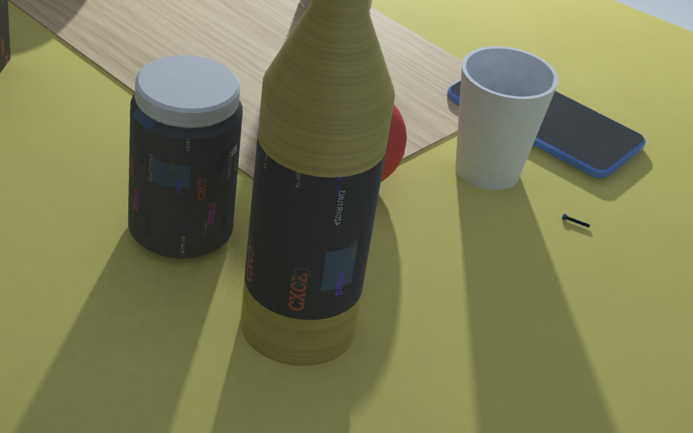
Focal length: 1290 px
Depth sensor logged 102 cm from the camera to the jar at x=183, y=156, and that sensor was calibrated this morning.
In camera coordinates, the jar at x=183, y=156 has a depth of 102 cm.
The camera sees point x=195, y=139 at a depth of 101 cm.
